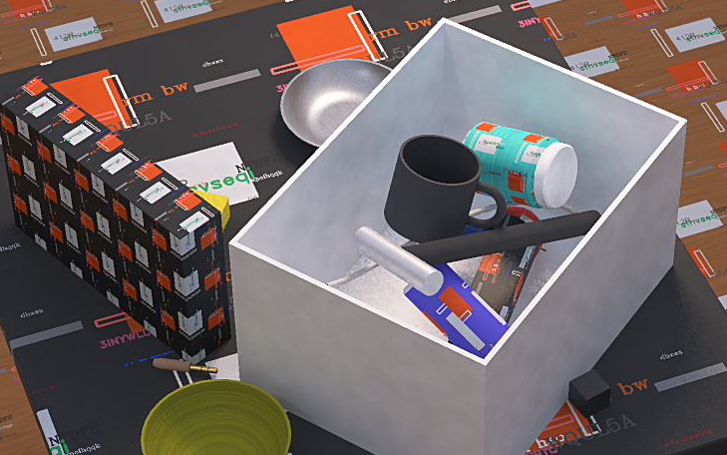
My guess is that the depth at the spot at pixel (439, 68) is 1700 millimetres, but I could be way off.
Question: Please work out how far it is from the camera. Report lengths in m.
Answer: Approx. 2.86 m.

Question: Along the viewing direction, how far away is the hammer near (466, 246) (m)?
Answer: Approx. 2.63 m.

